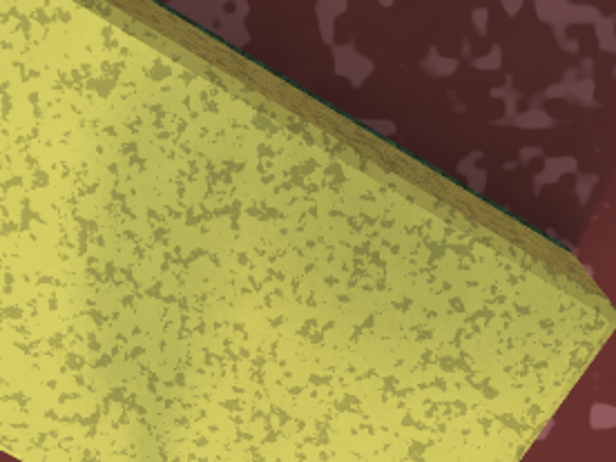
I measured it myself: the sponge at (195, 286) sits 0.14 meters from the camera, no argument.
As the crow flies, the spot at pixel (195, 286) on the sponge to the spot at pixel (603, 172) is 0.08 meters.
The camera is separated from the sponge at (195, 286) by 0.14 meters.
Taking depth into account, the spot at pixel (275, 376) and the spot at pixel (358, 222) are 0.03 meters apart.
